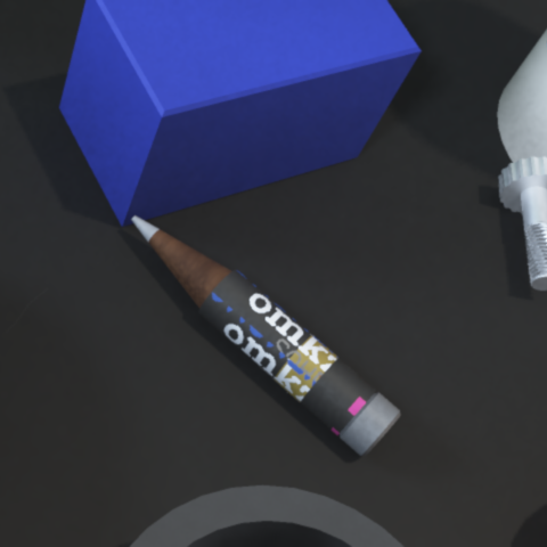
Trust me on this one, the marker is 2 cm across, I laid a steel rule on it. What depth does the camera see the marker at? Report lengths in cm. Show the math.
Real size ≈ 2.0 cm (given)
Edges: (239, 348), (277, 304)
Size in pixels = √((277 − 239)² + (348 − 304)²) = 58 px
Focal length ≈ 1240 px
Distance from the camera = focal length × real size ÷ size in pixels = 1240 × 2.0 ÷ 58 = 42.8 cm
